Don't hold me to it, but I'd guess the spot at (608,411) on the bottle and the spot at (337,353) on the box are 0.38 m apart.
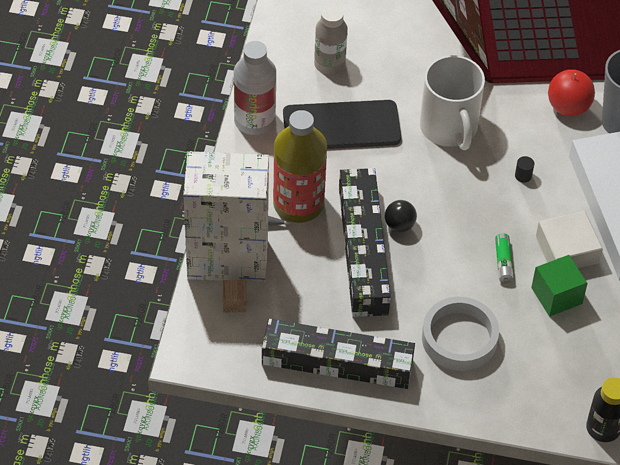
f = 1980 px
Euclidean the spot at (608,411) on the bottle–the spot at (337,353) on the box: 0.33 m
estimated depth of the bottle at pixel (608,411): 2.33 m
